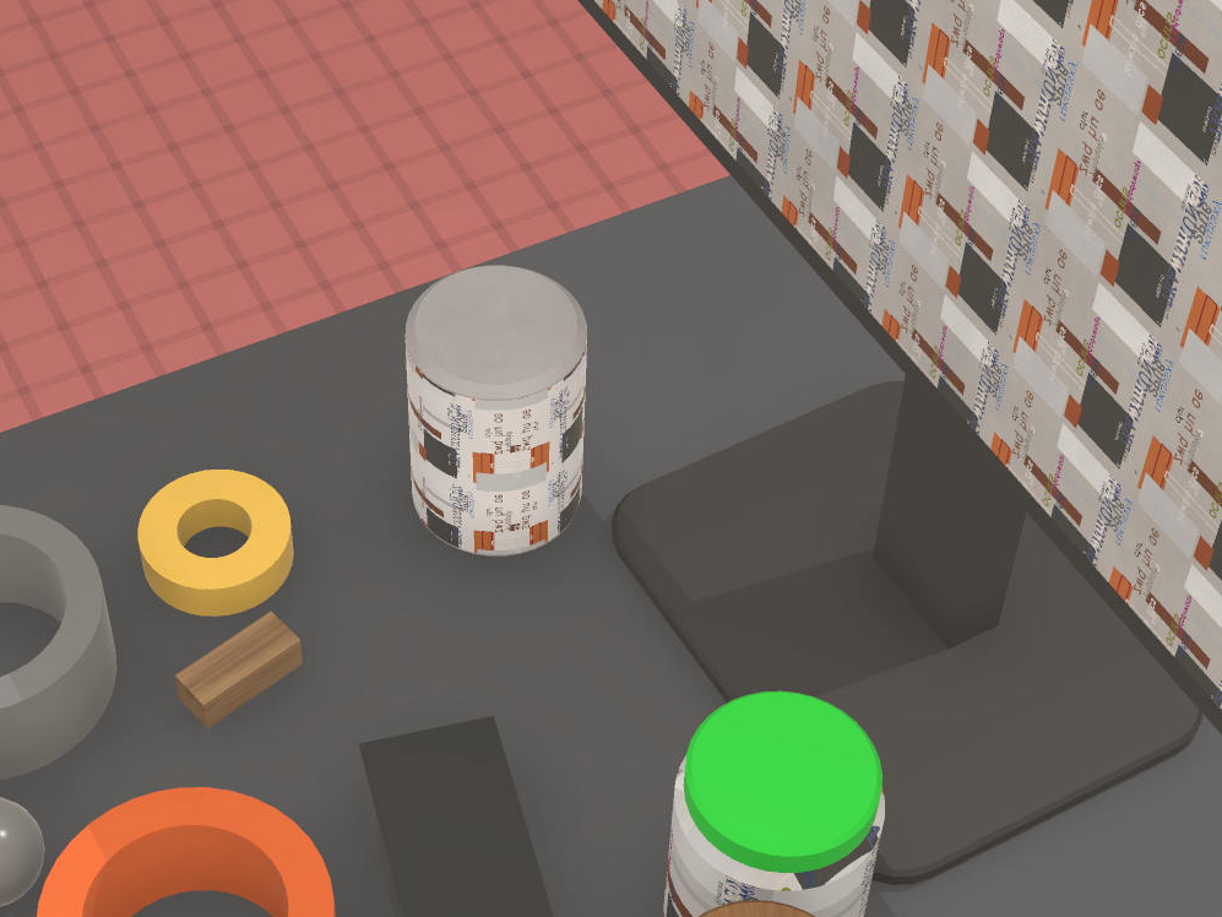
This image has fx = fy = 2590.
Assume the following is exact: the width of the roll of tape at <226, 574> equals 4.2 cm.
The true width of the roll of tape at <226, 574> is 4.2 cm.
